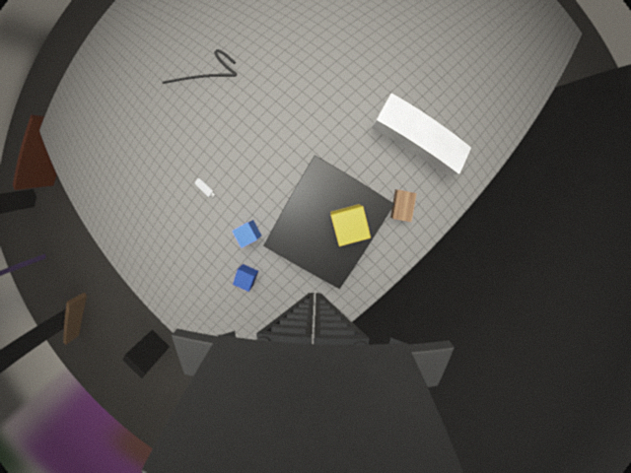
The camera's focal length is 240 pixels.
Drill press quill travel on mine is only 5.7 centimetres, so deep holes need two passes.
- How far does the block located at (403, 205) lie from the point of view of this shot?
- approximately 35.6 centimetres
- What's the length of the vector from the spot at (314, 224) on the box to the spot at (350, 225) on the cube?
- approximately 6.6 centimetres
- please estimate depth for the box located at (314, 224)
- approximately 35.6 centimetres
